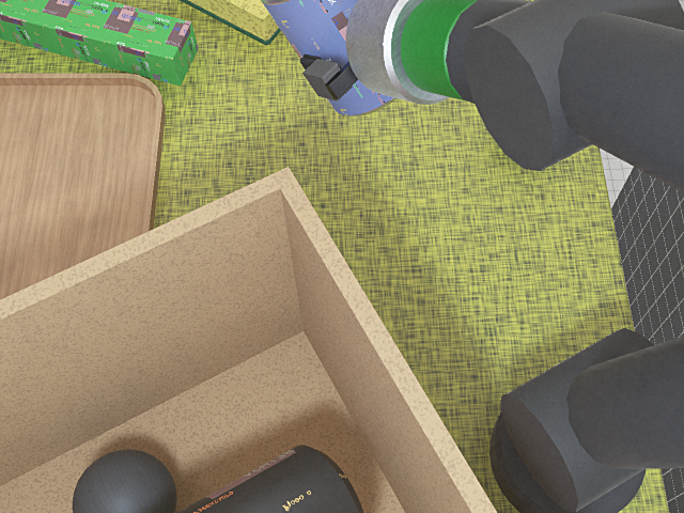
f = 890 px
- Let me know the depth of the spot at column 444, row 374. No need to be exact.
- The depth is 66 cm.
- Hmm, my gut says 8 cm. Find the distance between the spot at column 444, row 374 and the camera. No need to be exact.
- About 66 cm.
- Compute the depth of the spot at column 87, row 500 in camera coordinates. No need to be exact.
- 57 cm.
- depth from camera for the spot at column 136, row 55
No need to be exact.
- The depth is 76 cm.
